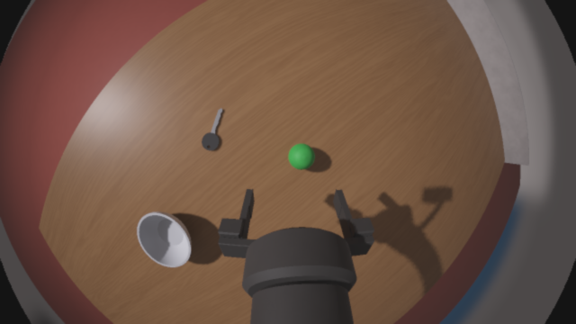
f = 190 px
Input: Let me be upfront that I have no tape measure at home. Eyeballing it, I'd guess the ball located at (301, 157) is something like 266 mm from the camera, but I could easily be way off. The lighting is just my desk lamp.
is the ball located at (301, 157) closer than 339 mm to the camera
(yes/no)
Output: yes
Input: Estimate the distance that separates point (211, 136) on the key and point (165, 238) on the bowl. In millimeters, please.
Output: 173 mm
